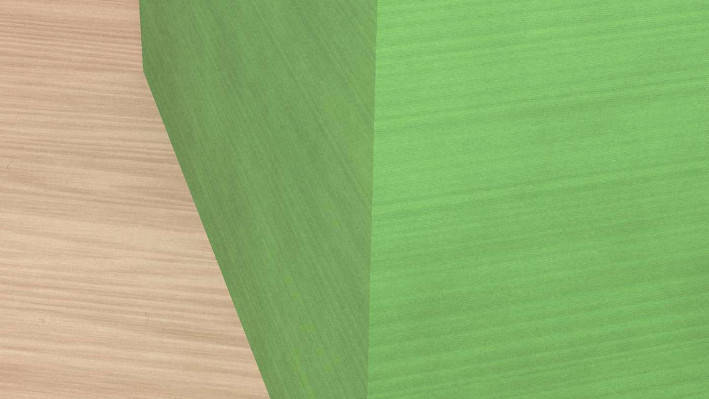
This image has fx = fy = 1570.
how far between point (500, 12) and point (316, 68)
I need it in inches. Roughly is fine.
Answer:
about 3 in
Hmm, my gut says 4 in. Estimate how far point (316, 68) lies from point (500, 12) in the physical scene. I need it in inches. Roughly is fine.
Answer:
about 3 in
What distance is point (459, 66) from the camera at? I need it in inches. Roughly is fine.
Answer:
about 16 in
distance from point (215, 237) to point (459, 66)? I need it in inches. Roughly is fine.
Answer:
about 11 in
